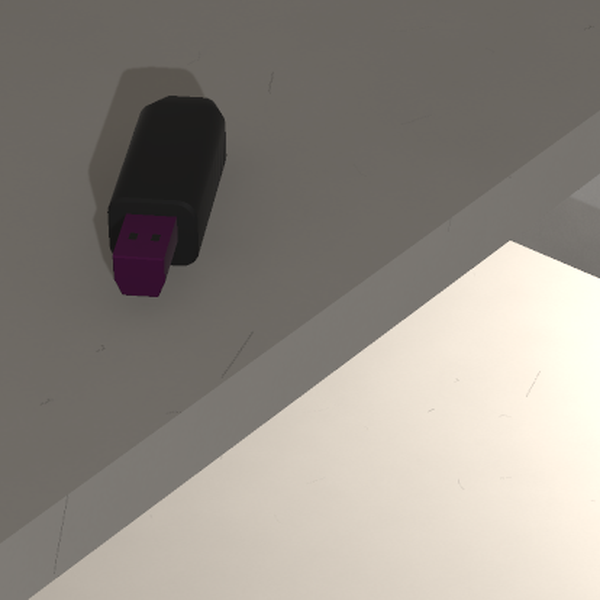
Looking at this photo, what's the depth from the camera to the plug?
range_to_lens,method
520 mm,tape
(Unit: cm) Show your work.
Depth = 52.0 cm (as stated)
No estimate is needed, so the answer is 52.0 cm.
